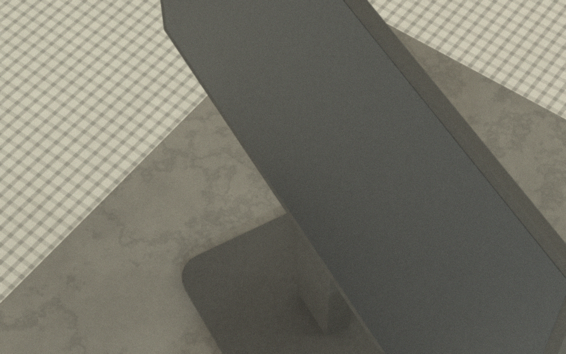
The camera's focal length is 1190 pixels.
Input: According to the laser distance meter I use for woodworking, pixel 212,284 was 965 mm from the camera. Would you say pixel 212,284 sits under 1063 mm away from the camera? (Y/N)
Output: Y
